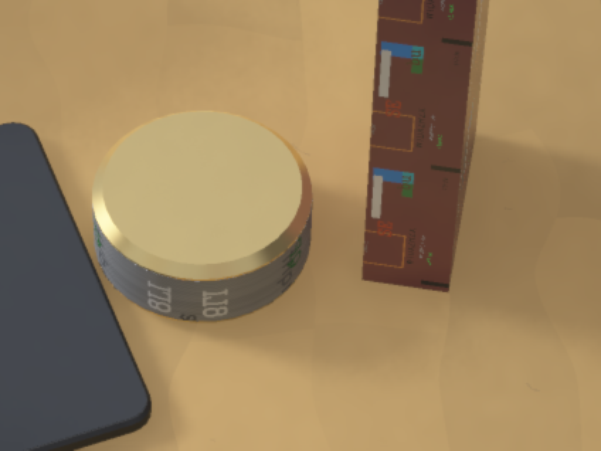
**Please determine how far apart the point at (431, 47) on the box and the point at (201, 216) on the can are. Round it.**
roughly 13 centimeters

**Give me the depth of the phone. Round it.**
roughly 109 centimeters

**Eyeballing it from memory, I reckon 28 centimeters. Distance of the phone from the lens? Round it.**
roughly 109 centimeters

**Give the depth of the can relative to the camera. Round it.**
roughly 108 centimeters

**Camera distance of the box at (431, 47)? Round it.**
roughly 100 centimeters

